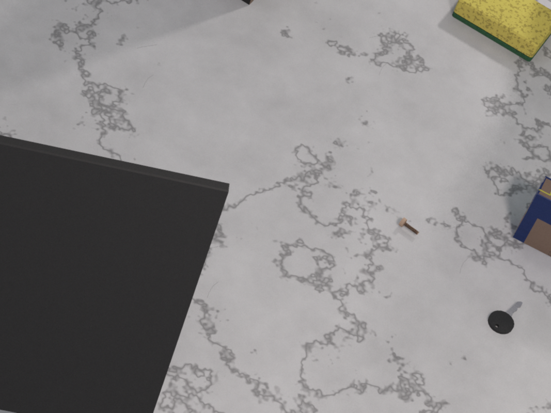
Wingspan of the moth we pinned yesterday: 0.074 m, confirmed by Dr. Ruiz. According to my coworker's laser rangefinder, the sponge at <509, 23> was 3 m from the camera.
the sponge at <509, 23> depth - 3 m.
